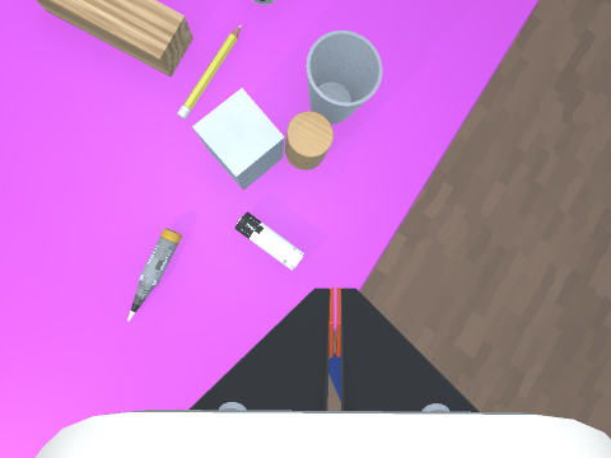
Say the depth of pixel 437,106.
17.5 inches

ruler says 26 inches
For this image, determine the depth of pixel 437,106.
26 inches

